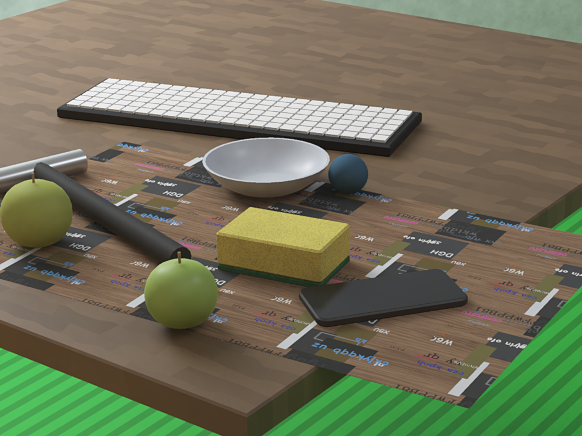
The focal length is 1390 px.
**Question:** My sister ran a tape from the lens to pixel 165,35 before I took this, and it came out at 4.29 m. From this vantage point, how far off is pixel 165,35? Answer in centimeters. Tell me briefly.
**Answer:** The range from the camera to pixel 165,35 is 429 cm.

